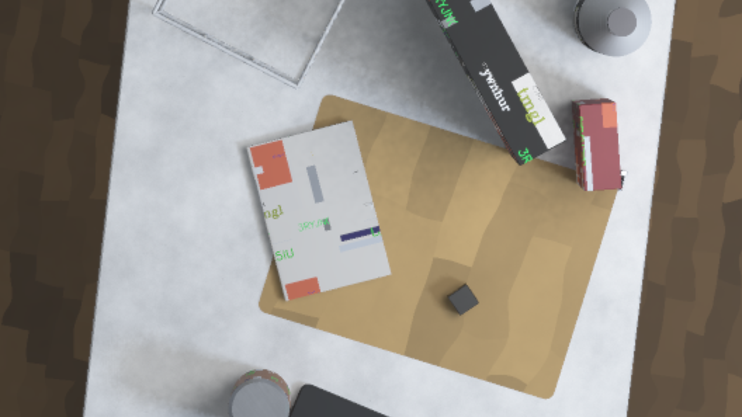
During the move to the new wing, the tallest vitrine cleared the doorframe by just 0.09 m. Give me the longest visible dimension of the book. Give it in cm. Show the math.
Depth ≈ 506.6 cm
Edge pixels: (299, 133), (338, 287)
Size in the image = √((338 − 299)² + (287 − 133)²) = 159 px
Focal length ≈ 4600 px
Physical size = depth × size in the image ÷ focal length = 506.6 × 159 ÷ 4600 = 17.5 cm
